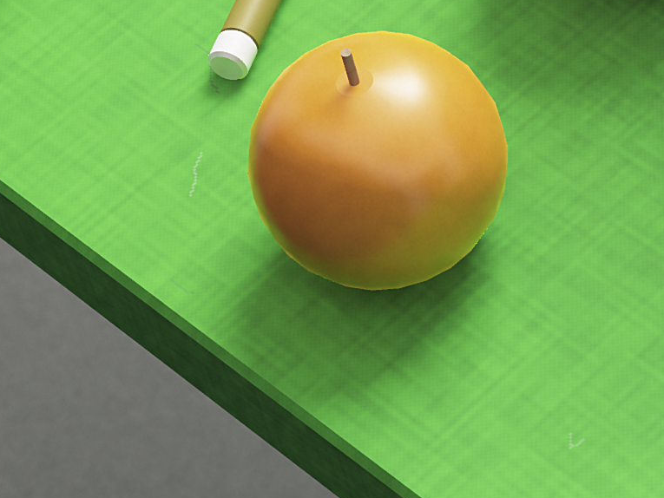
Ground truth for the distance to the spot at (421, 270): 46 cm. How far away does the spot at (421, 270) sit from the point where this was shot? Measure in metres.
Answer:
0.46 metres.
